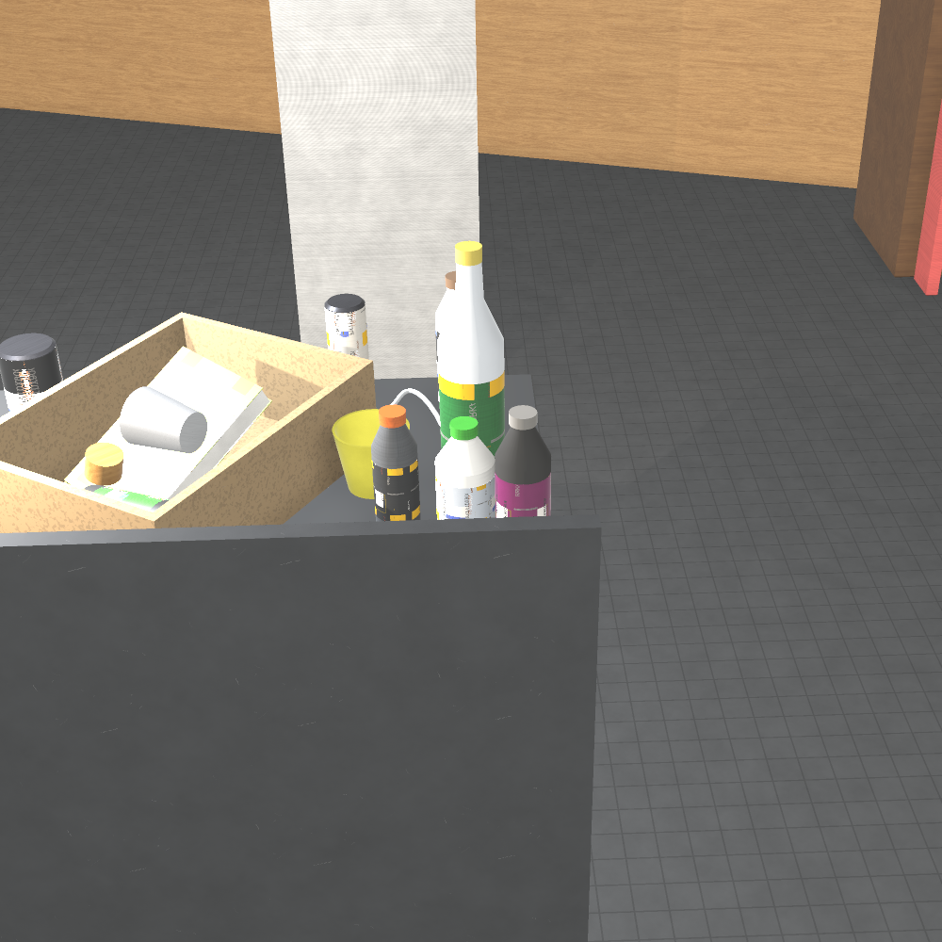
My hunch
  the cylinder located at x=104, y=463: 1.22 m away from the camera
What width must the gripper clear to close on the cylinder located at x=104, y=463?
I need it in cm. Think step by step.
Depth ≈ 154.8 cm
Opposite edges: (84, 463), (123, 465)
Span in pixels = √((123 − 84)² + (465 − 463)²) = 39 px
Focal length ≈ 1410 px
Actual span = depth × span in pixels / focal length = 154.8 × 39 / 1410 = 4.3 cm
